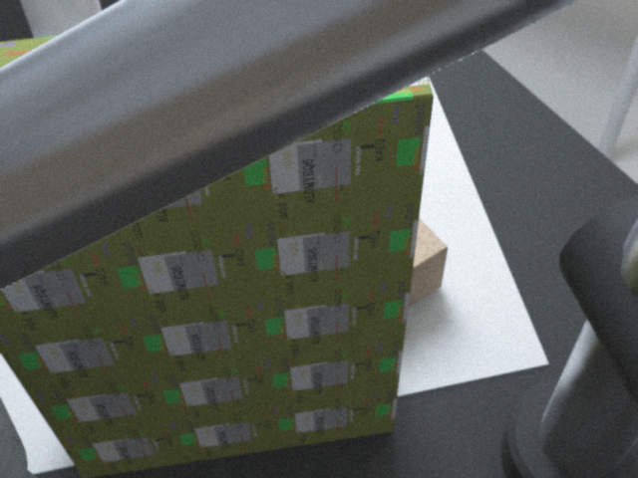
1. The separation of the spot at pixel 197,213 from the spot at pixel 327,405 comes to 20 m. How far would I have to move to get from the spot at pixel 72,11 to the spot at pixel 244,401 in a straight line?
35 cm.
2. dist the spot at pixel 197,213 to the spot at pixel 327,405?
About 19.6 cm, going by the photo. Is 20 m a typo?
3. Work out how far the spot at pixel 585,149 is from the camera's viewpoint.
67.2 cm.
